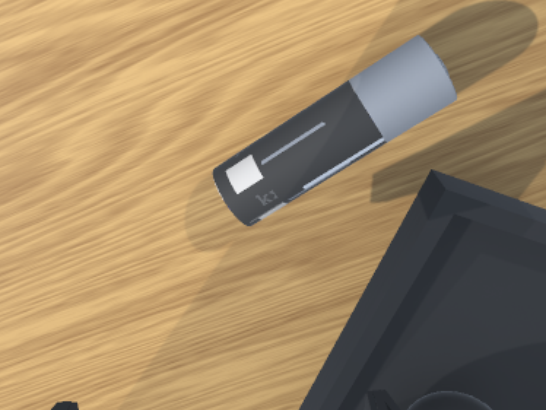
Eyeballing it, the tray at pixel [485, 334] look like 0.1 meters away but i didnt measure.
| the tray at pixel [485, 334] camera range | 0.213 meters |
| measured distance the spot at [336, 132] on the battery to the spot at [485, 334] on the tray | 0.11 meters |
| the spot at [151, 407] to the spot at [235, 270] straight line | 0.075 meters |
